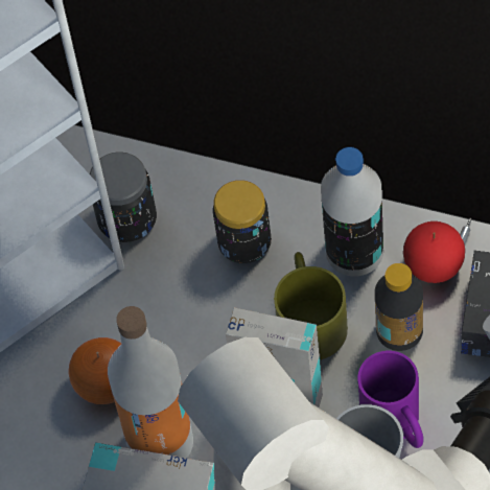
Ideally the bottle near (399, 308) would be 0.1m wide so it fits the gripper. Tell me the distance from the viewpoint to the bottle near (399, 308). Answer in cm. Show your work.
Actual span ~ 5.4 cm
Opposite edges: (375, 307), (422, 307)
Apparent span = 422 - 375 = 47 px
Focal length ~ 2340 px
Distance = focal length * actual span / apparent span = 2340 * 5.4 / 47 = 268.9 cm
